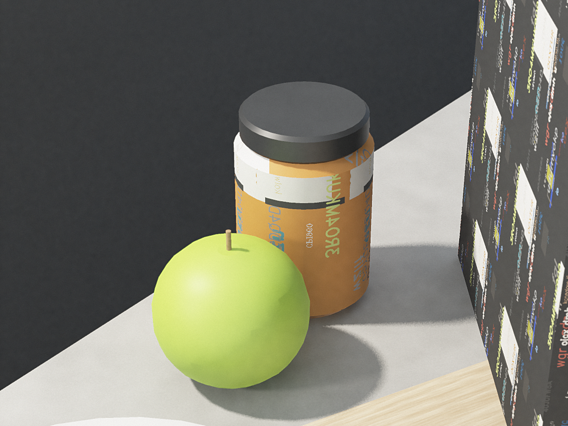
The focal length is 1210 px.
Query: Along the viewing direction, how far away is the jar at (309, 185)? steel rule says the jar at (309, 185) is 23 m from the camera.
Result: I think there's been a mix-up: it looks like 23.3 inches, not 23 m.
